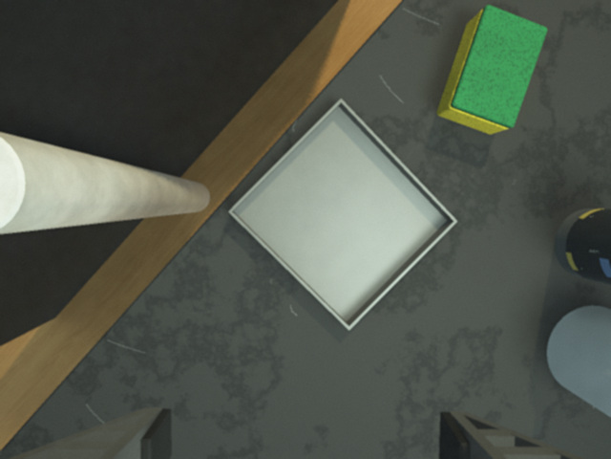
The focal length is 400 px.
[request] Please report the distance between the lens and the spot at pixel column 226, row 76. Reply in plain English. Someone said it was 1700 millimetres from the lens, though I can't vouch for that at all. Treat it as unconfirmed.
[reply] The camera is separated from the spot at pixel column 226, row 76 by 887 millimetres.
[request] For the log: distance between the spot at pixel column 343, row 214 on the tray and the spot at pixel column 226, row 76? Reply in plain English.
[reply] The segment joining the spot at pixel column 343, row 214 on the tray and the spot at pixel column 226, row 76 has a length of 648 millimetres.
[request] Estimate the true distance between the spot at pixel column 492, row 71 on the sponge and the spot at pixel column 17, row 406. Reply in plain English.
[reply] A straight line from the spot at pixel column 492, row 71 on the sponge to the spot at pixel column 17, row 406 would be 1511 millimetres long.
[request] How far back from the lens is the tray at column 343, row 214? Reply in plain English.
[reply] The camera depth at the tray at column 343, row 214 is 363 millimetres.
